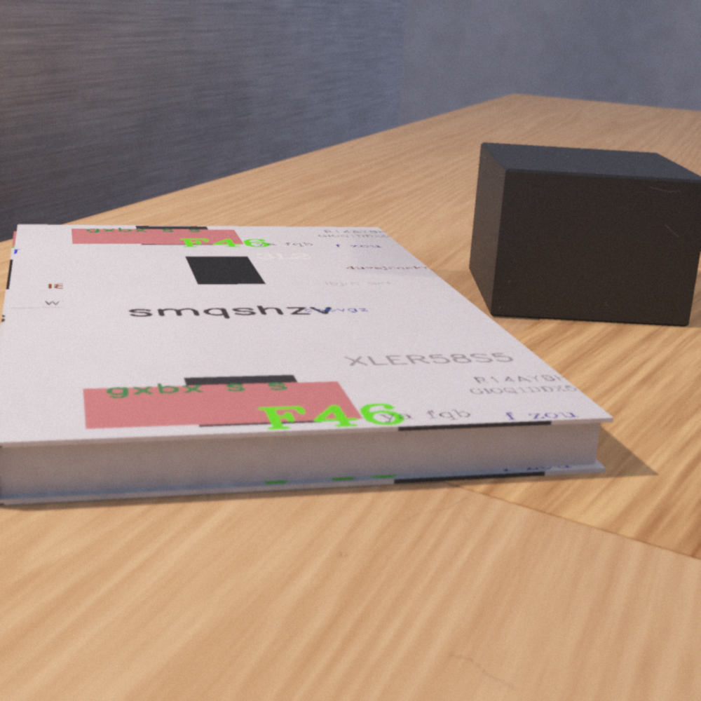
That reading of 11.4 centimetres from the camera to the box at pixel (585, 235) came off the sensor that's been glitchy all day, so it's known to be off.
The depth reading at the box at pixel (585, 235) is 32.6 centimetres.
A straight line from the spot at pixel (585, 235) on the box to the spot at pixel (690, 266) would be 3.3 centimetres long.
